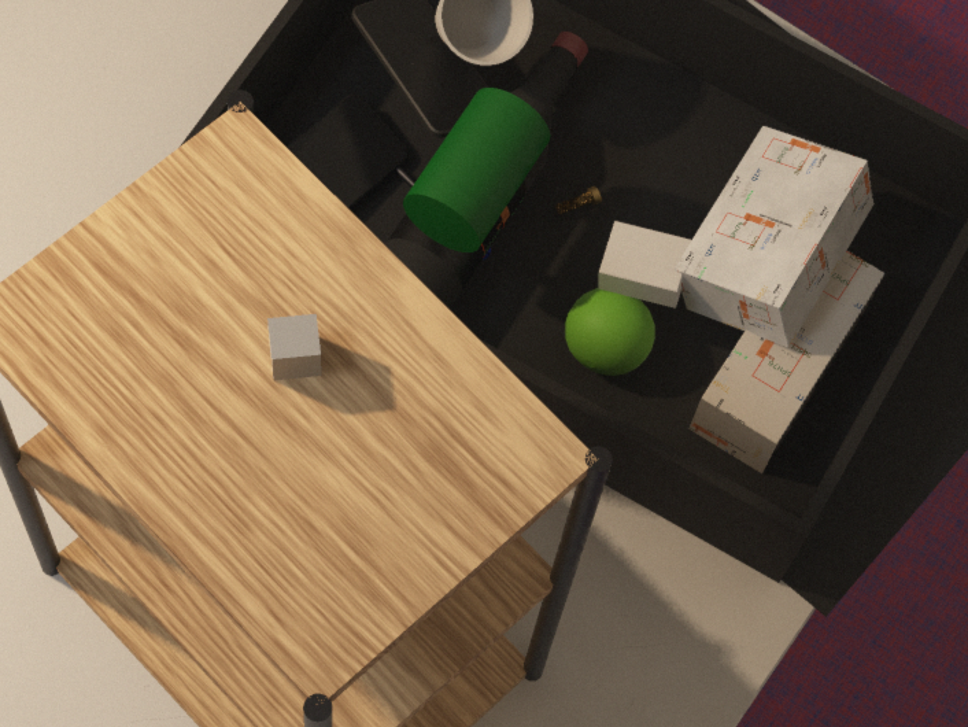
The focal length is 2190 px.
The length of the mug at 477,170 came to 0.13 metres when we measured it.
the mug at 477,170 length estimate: 0.13 metres
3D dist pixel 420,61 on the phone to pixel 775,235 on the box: 0.33 metres
